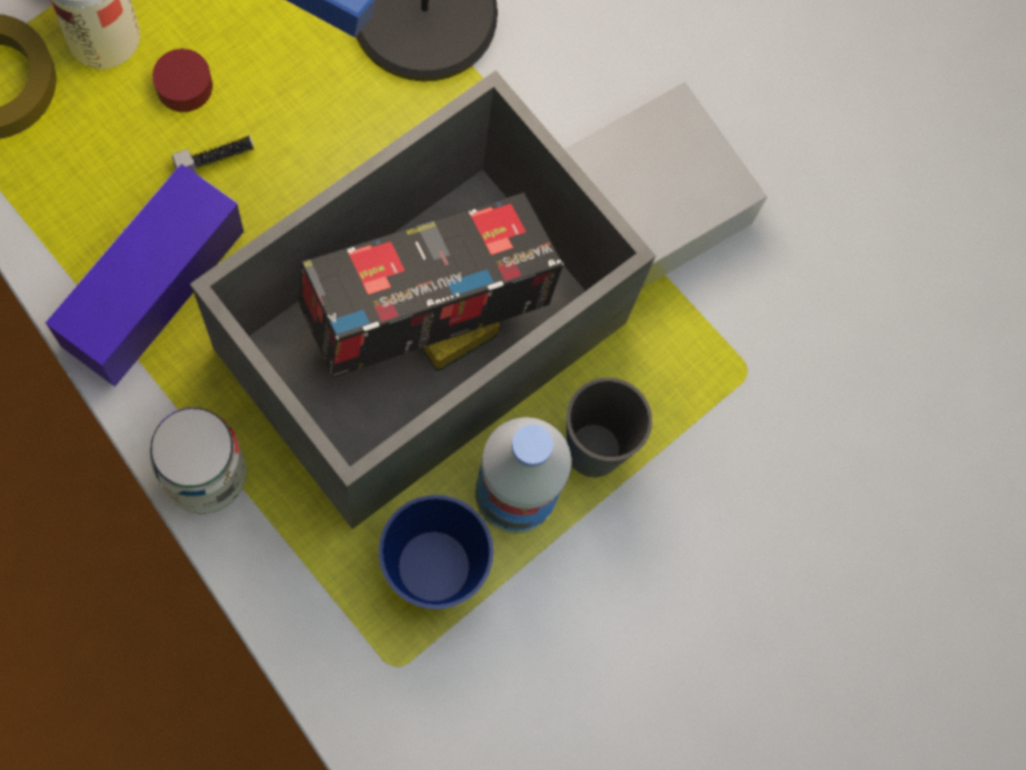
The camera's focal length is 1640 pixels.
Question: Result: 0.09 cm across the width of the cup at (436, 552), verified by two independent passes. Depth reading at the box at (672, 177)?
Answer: 1.41 meters

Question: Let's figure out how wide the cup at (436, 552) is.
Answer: 0.09 cm can't be right. It looks like about 0.09 meters.

